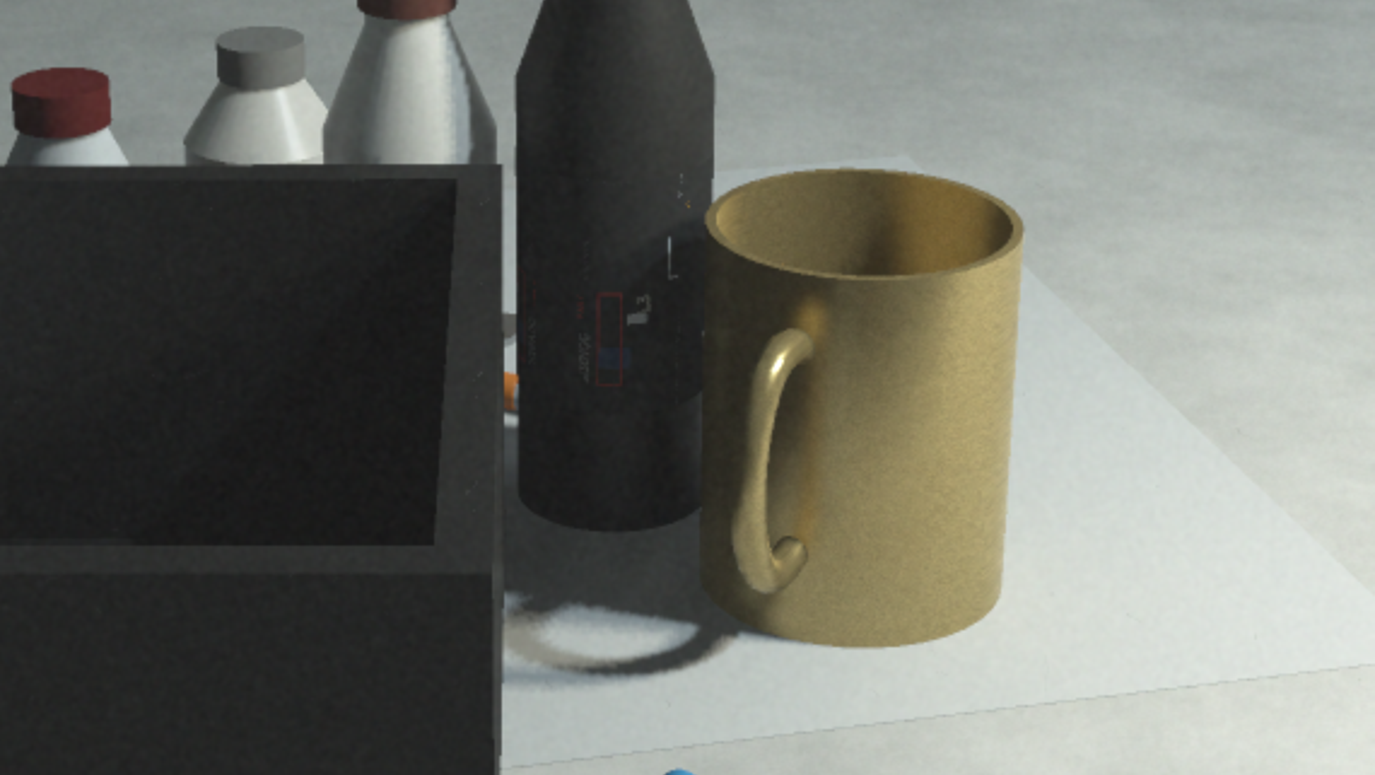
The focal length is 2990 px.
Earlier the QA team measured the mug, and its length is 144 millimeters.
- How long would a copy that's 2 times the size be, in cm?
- 28.8 centimetres
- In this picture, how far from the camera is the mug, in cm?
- 82.7 centimetres
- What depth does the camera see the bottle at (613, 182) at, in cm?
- 88.3 centimetres
